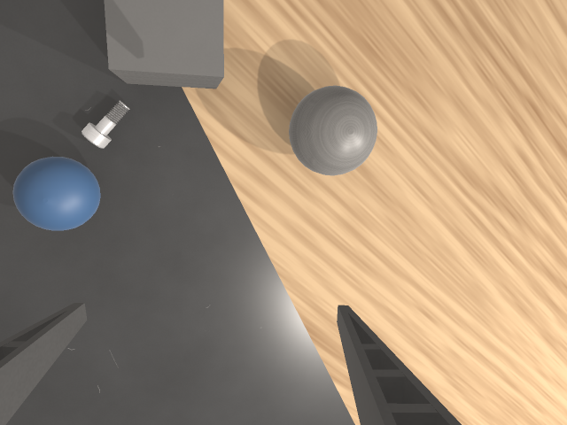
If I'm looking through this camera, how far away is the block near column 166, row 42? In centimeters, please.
Approx. 17.7 centimeters.
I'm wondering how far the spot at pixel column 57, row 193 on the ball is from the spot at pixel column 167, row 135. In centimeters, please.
Approx. 7.6 centimeters.
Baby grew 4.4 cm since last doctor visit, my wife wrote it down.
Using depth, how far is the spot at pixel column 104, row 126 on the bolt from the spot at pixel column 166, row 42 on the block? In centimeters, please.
Approx. 7.1 centimeters.
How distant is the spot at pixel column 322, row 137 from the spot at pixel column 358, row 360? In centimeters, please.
Approx. 15 centimeters.
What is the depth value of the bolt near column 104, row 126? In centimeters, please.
Approx. 21.7 centimeters.
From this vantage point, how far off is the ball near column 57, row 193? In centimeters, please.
Approx. 19.1 centimeters.
